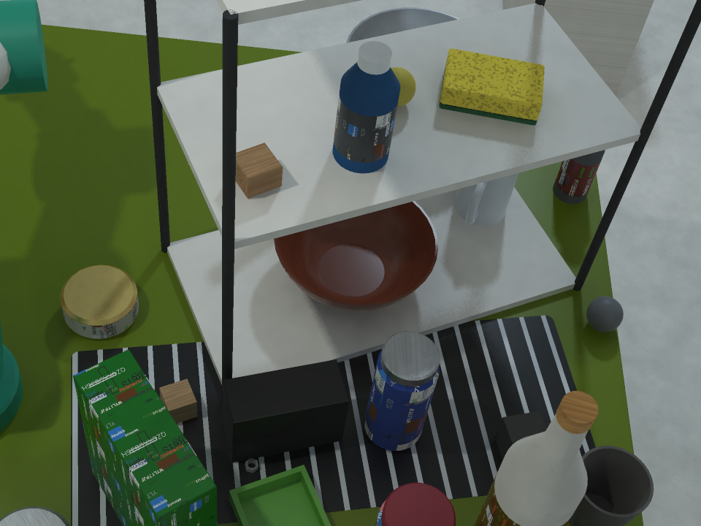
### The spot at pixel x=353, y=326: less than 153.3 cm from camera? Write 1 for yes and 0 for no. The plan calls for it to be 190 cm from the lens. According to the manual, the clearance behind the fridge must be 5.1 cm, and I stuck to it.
1

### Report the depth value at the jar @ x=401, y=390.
104.1 cm or so.

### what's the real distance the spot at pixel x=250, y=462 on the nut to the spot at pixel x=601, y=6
I'd say 149.2 cm.

